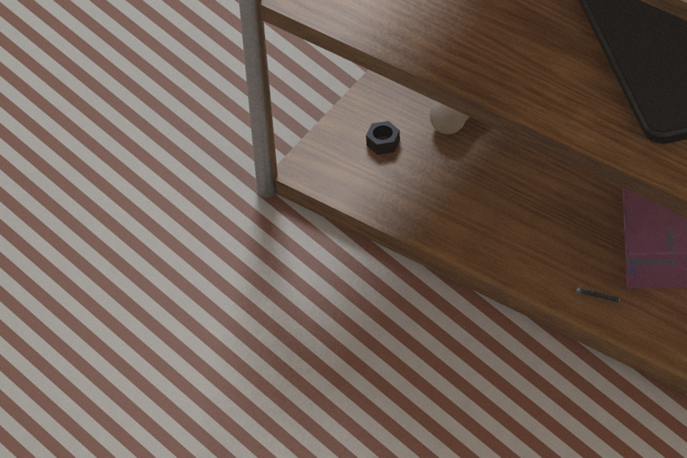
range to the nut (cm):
200
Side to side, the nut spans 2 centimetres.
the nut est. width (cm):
2
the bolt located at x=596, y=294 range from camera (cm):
210
